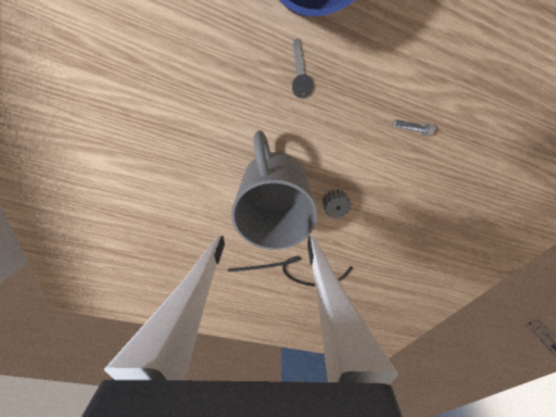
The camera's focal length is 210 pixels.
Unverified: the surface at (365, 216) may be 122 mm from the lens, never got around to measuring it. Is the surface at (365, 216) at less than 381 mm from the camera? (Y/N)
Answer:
Y
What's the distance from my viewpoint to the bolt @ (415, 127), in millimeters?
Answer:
233
